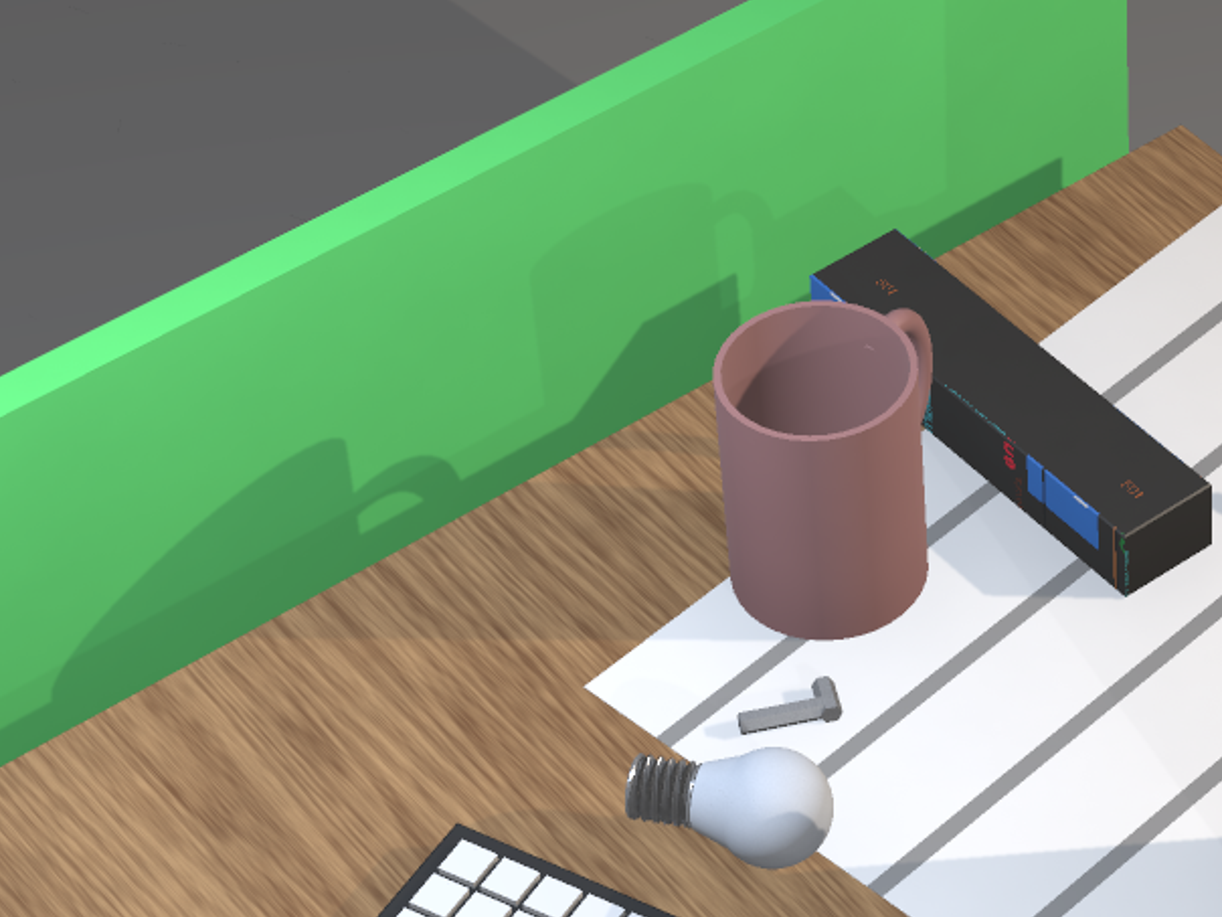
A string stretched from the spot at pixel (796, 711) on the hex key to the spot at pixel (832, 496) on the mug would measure 0.09 m.
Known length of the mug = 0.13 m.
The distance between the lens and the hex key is 1.9 m.
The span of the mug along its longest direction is 0.13 m.
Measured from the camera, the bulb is 1.82 m away.
